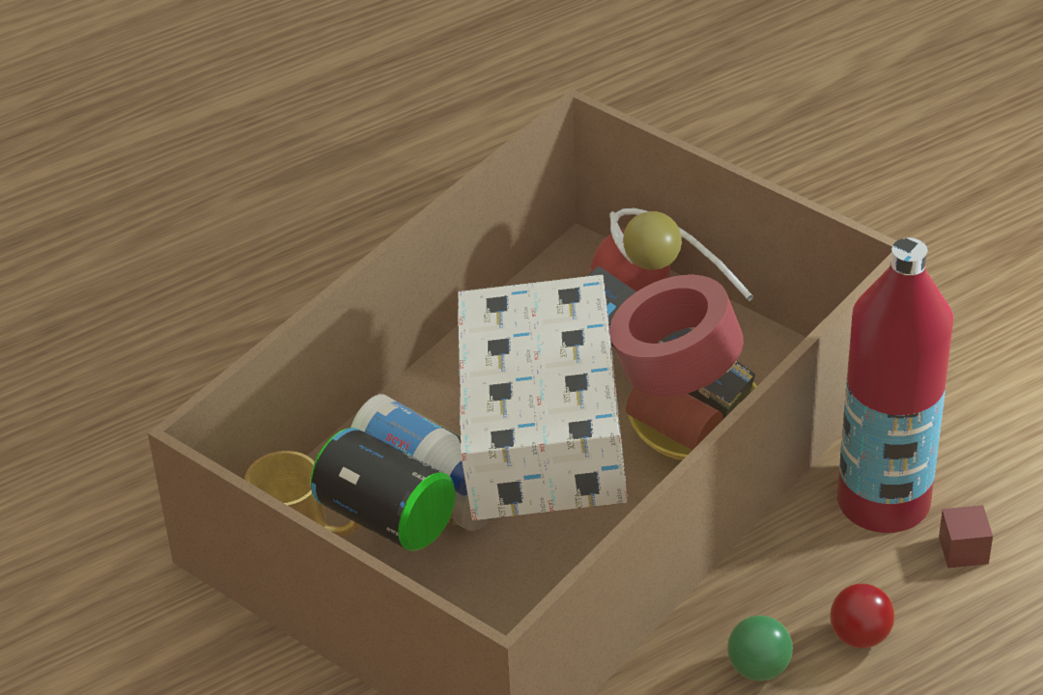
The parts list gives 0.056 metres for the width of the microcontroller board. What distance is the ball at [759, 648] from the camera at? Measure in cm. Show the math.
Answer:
True size ≈ 5.6 cm
Edge pixels: (727, 647), (792, 647)
Size in pixels = 792 - 727 = 65 px
Focal length ≈ 2490 px
Depth = focal length * true size / size in pixels = 2490 * 5.6 / 65 = 214.5 cm
